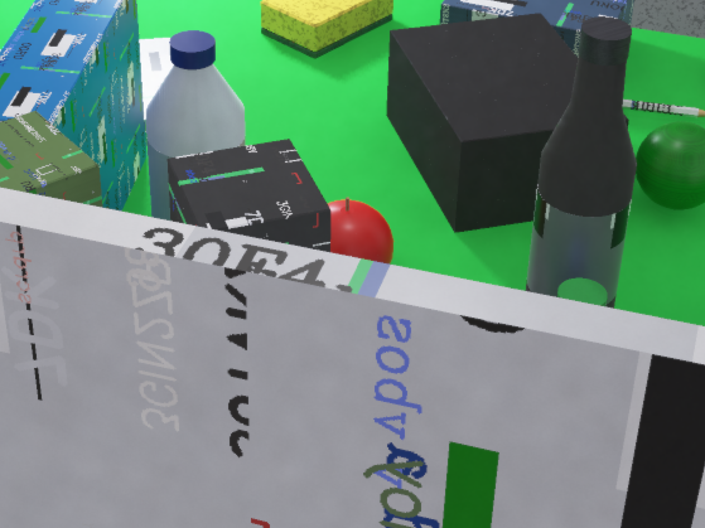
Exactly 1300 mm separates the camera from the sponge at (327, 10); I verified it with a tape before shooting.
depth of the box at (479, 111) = 1082 mm
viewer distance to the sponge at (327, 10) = 1300 mm
